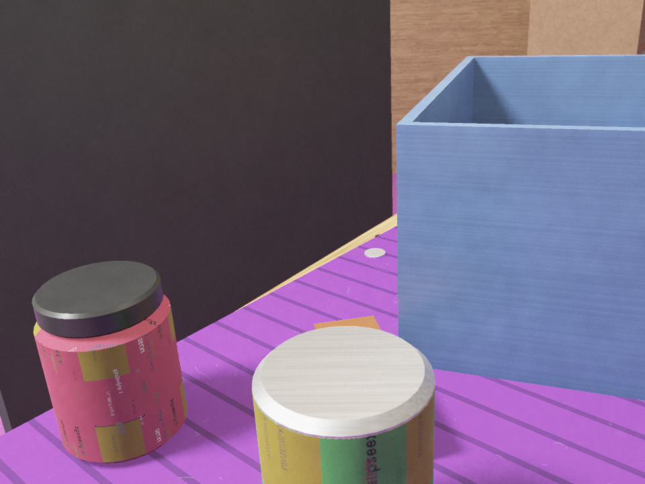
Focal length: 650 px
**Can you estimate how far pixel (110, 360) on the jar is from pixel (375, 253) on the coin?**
33.1cm.

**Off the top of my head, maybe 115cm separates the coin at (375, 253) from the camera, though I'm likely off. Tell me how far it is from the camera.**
62.8cm.

